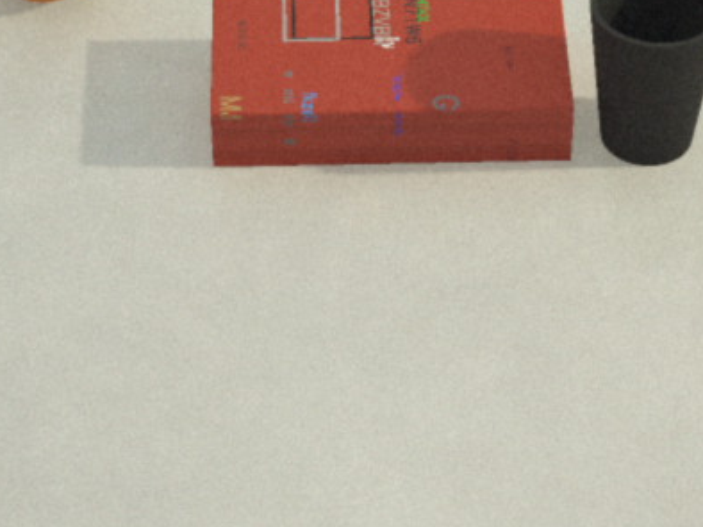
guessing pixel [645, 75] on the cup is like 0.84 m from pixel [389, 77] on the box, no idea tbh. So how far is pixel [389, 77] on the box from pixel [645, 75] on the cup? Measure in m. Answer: 0.13 meters
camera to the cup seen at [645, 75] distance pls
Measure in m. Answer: 1.39 meters
